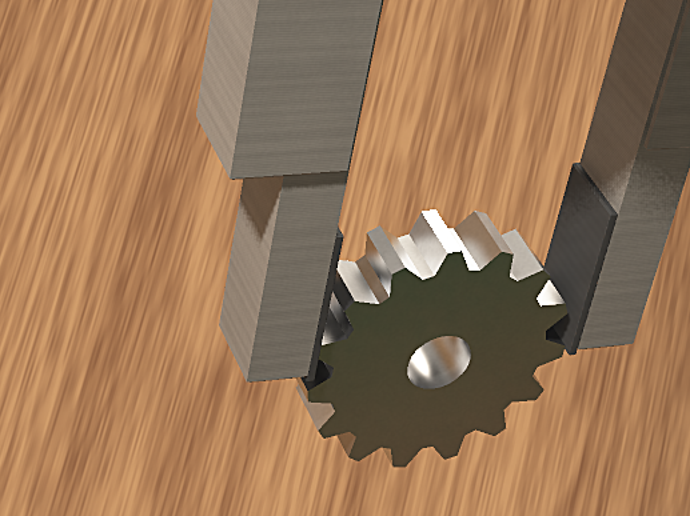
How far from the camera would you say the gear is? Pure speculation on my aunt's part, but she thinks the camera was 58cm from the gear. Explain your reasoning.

Real size ≈ 5.5 cm
Edges: (303, 399), (547, 273)
Size in pixels = √((547 - 303)² + (399 - 273)²) = 275 px
Focal length ≈ 2210 px
Distance = focal length × real size / size in pixels = 2210 × 5.5 / 275 = 44.2 cm
